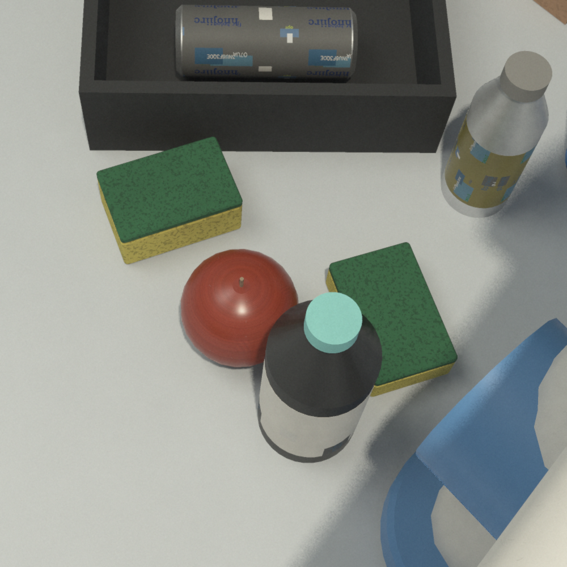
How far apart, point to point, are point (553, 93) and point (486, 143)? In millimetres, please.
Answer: Around 166mm, point to point.
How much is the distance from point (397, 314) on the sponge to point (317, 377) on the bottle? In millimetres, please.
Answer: roughly 150mm
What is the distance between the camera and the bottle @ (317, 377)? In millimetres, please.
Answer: The camera is 586mm from the bottle @ (317, 377).
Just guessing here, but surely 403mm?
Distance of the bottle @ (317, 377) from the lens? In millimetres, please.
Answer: It's roughly 586mm from the lens.
